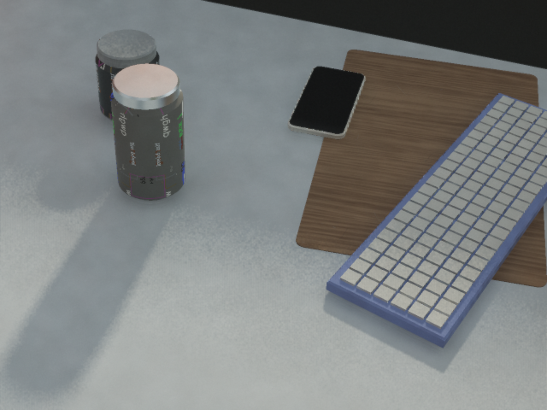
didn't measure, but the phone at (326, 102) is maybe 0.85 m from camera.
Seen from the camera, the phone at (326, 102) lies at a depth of 1.138 m.
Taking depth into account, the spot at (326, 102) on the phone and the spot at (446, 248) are 0.3 m apart.
